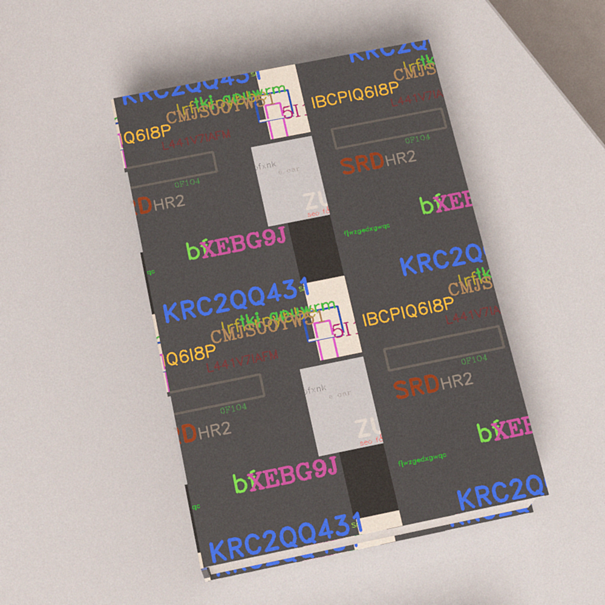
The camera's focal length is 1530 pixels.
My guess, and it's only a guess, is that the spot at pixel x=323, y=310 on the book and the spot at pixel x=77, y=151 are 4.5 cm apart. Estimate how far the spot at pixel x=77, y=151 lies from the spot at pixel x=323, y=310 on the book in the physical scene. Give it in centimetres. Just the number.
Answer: 12.4
